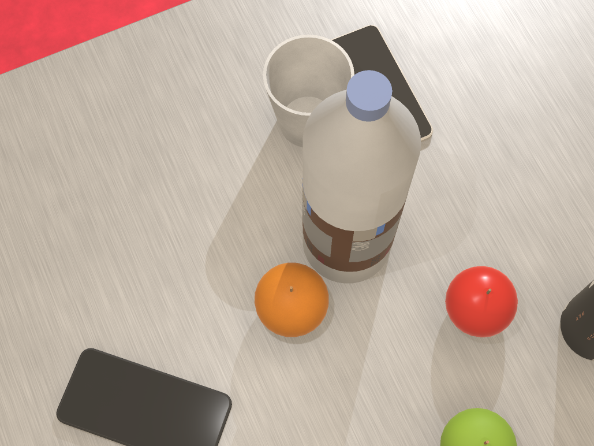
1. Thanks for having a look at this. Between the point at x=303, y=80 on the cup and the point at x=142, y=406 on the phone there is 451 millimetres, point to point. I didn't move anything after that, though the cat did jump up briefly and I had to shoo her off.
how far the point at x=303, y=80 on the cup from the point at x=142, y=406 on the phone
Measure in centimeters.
Using the given value, 45.1cm.
